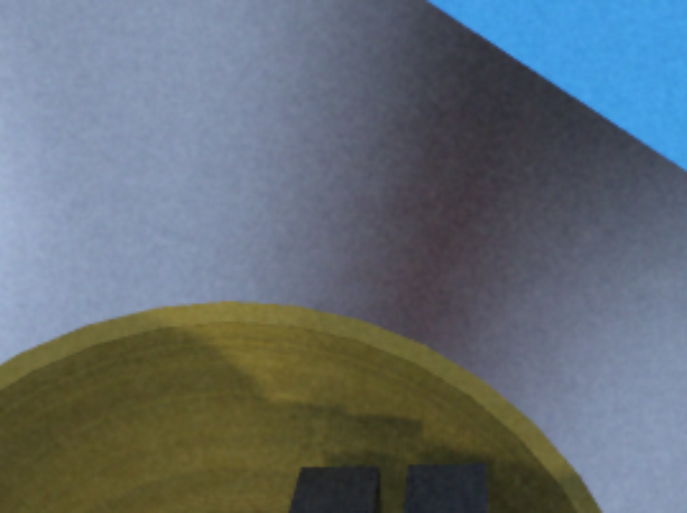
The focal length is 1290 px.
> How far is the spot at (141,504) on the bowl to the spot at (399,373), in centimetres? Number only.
4.2
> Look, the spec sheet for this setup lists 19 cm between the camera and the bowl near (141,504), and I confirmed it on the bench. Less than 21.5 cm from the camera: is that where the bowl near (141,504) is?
Yes.
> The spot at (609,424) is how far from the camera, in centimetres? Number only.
21.2
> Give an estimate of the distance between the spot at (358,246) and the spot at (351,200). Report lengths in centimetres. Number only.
0.9
